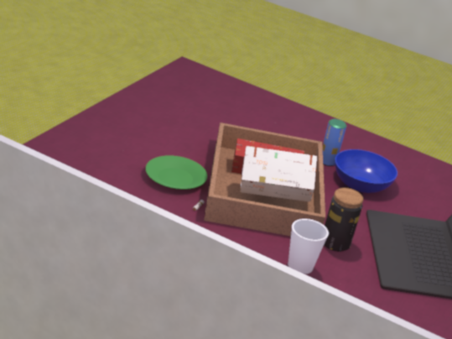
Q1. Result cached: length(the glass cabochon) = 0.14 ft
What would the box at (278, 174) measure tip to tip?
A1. Roughly 0.6 ft

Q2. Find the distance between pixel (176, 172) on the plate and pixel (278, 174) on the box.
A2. Roughly 1 ft

